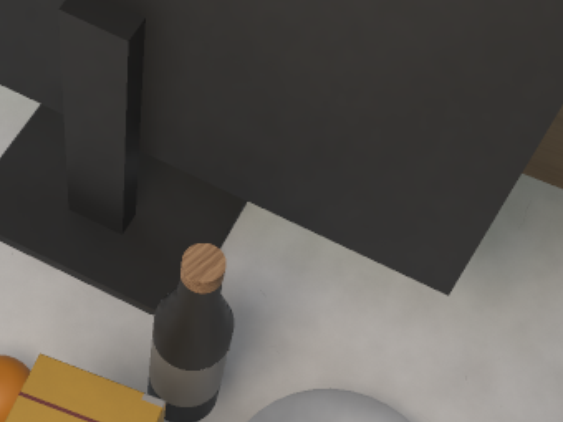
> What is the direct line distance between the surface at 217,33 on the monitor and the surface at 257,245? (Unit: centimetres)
30.2 centimeters
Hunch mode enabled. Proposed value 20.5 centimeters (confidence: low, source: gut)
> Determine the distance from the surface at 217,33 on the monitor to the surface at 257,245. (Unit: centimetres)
30.2 centimeters
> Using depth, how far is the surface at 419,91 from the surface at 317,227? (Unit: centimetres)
20.9 centimeters
